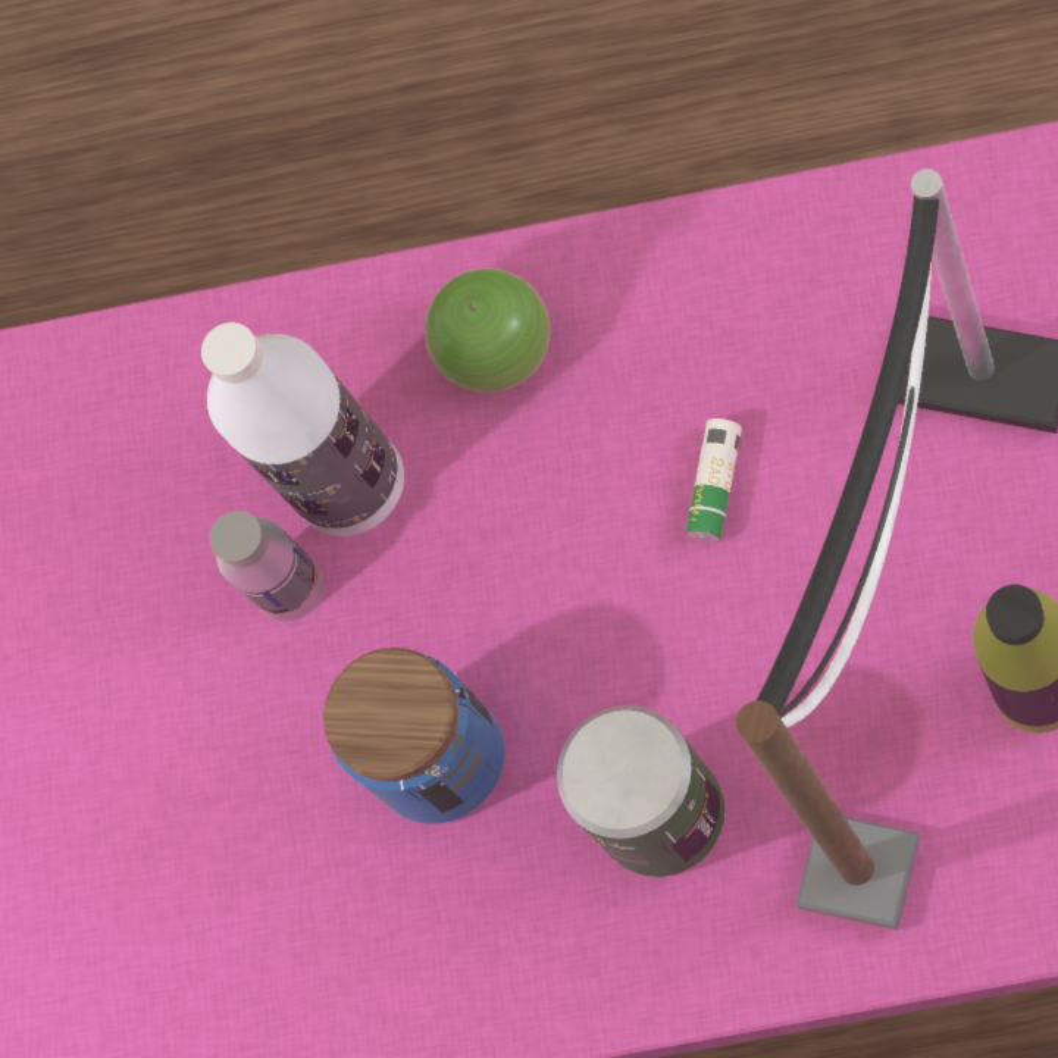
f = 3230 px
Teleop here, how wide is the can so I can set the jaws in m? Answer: 0.07 metres
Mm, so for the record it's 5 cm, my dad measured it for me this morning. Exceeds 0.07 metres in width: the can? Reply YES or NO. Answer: NO
